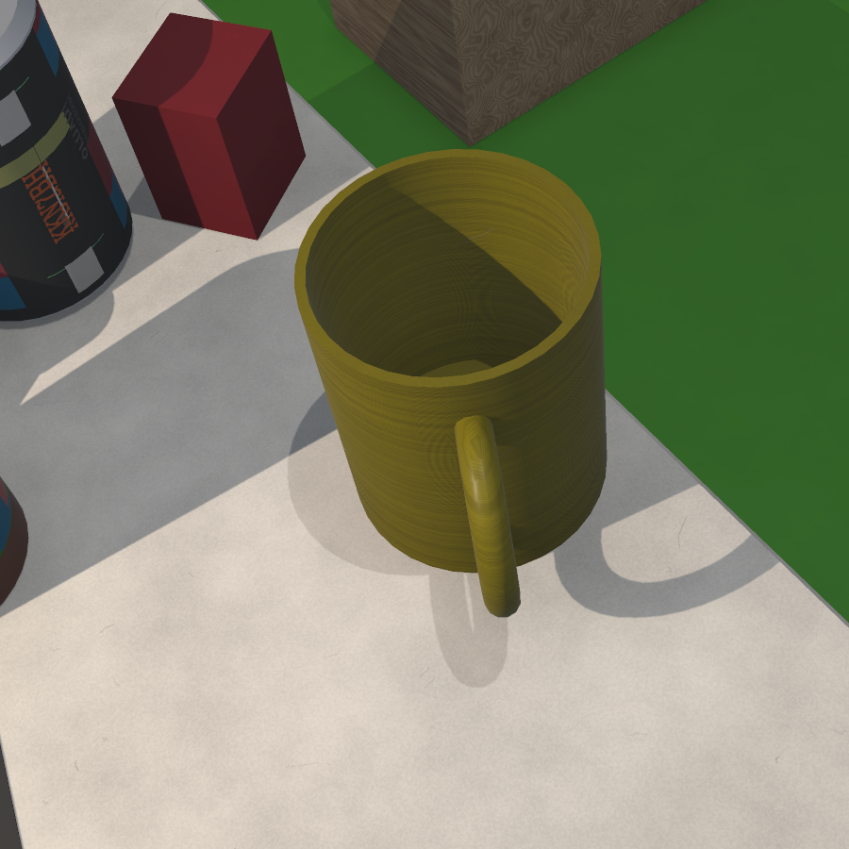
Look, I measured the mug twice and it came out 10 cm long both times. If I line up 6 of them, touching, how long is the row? Going by the figure you gave, it's 60 cm.
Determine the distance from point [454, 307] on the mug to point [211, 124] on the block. 8 cm
